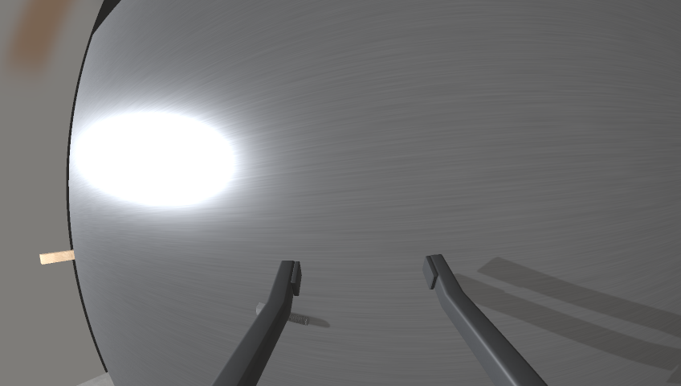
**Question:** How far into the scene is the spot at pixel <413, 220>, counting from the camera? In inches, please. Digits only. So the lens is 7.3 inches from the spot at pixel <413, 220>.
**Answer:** 7.3

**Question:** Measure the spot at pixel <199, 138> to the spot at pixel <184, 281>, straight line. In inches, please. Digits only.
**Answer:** 6.6

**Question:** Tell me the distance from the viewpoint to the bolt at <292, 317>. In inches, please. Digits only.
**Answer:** 8.2

